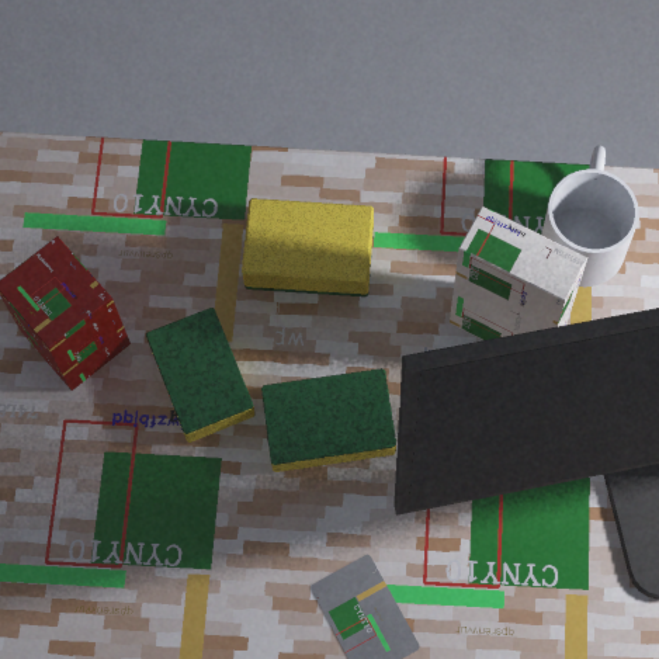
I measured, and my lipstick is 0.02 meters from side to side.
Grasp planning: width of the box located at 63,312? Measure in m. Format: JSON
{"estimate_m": 0.07}
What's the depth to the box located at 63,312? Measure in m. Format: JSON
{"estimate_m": 1.36}
